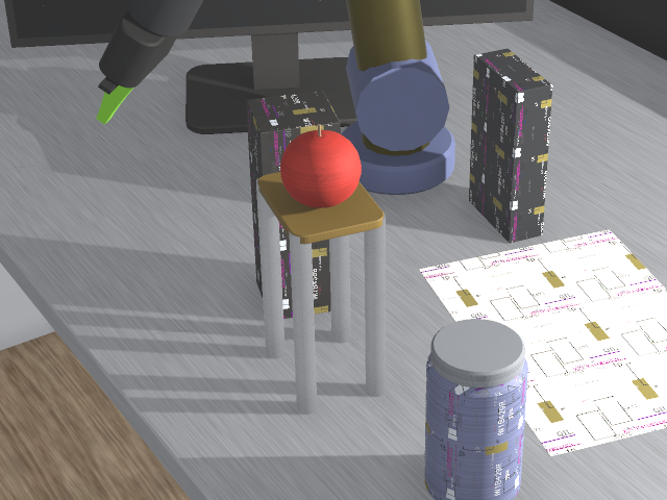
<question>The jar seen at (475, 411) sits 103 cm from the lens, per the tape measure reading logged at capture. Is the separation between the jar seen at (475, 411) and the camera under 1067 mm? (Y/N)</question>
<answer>Y</answer>
